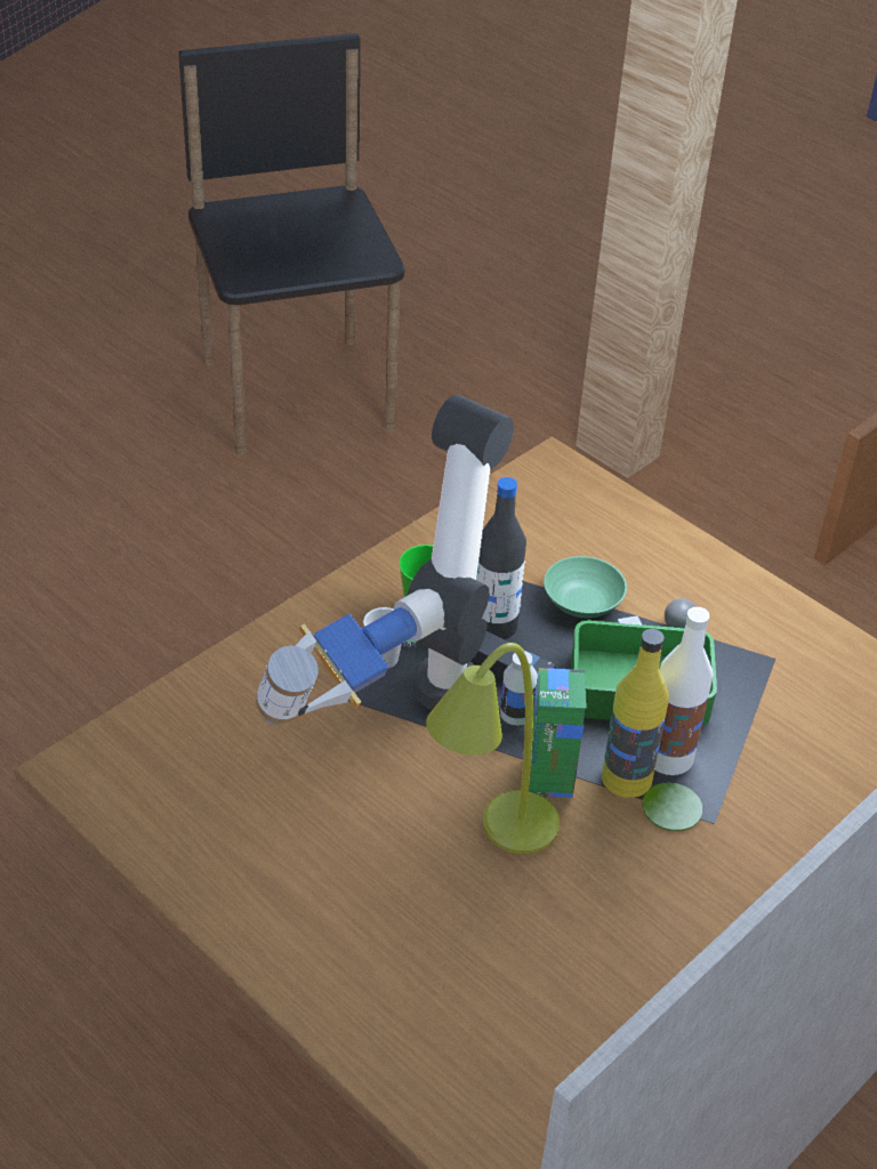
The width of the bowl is 0.13m.
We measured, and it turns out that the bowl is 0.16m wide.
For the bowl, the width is 0.16m.
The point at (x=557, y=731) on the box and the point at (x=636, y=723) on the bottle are 0.13m apart.
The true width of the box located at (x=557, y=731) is 0.08m.
